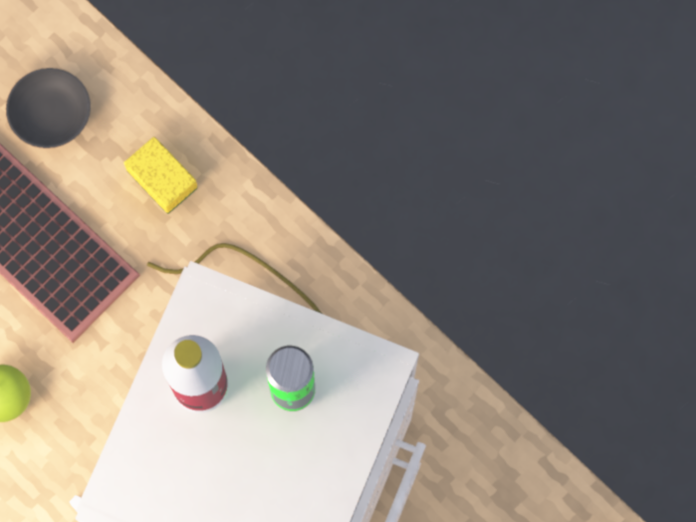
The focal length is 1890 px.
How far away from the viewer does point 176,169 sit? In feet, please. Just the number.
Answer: 8.5
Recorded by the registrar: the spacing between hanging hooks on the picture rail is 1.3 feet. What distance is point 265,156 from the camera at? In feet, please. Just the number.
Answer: 11.7
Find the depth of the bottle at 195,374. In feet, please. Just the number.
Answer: 6.8
